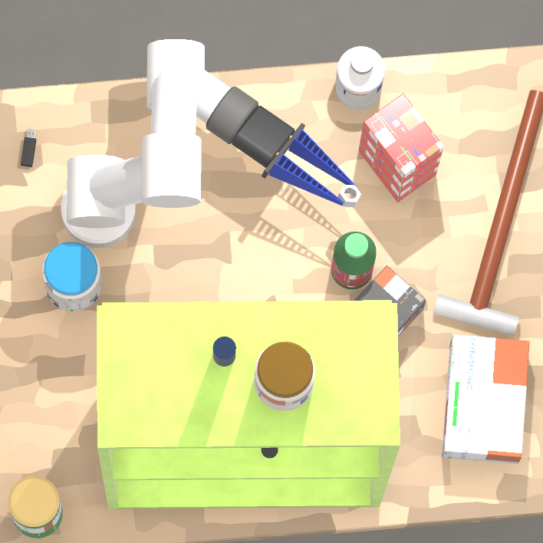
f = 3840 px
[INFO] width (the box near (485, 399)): 0.1 meters.
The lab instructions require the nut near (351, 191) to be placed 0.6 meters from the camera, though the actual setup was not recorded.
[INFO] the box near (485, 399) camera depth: 4.99 meters.
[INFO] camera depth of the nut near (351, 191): 5 meters.
